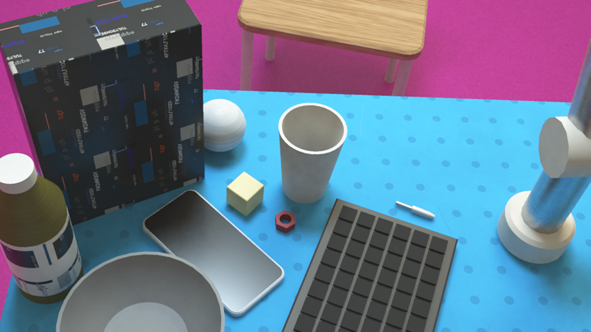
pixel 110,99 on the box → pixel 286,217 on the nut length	22.1cm
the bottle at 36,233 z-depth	57.6cm
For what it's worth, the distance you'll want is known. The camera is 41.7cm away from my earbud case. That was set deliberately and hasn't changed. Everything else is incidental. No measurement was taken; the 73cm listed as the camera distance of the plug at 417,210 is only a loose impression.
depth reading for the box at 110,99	61.5cm
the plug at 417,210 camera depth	75.5cm
